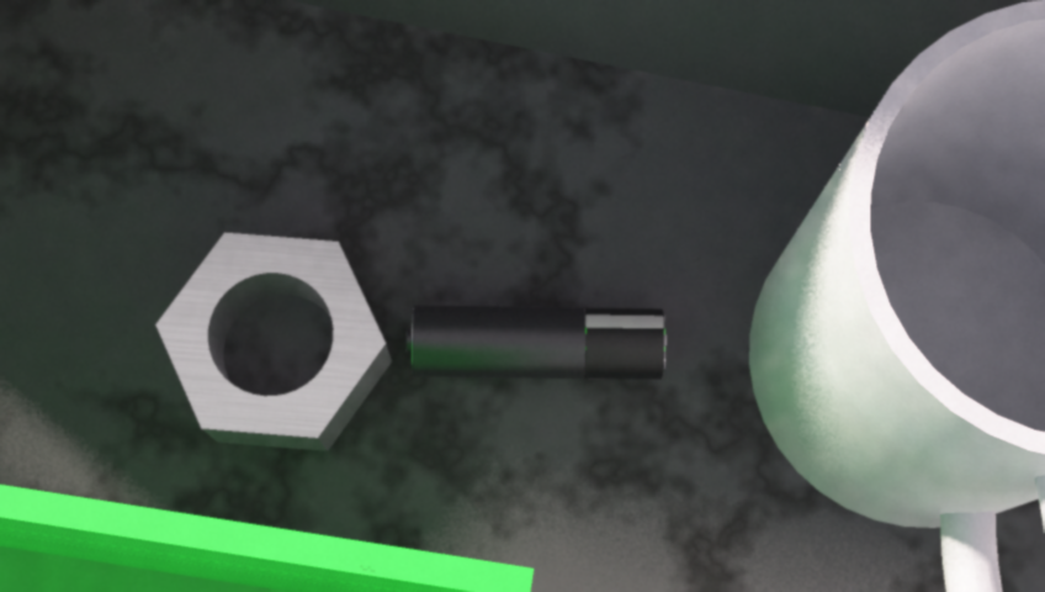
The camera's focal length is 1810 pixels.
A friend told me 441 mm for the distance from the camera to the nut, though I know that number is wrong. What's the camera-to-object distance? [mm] 356
